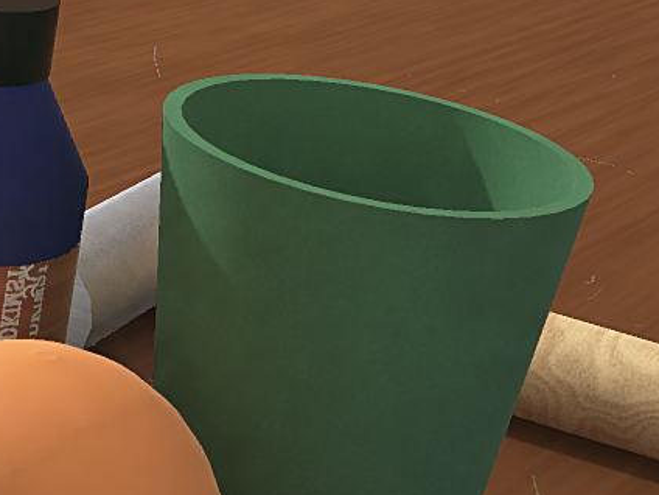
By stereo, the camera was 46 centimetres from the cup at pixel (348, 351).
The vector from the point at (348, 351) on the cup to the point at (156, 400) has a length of 3.9 centimetres.
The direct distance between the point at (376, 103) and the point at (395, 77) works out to 44.1 centimetres.
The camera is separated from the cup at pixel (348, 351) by 46 centimetres.
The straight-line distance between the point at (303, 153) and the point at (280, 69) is 42.2 centimetres.
